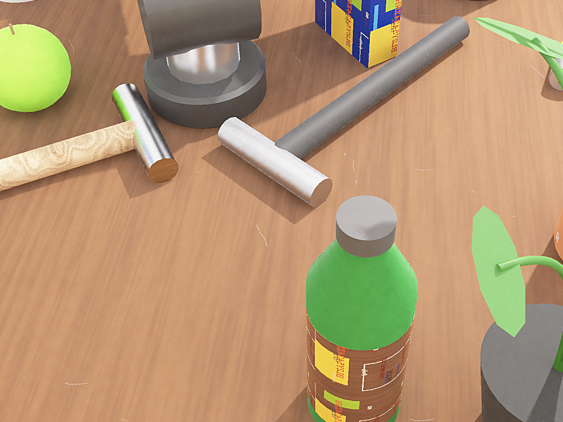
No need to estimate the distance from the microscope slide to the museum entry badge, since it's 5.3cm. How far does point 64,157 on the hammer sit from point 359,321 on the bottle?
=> From point 359,321 on the bottle to point 64,157 on the hammer it is 35.2cm.
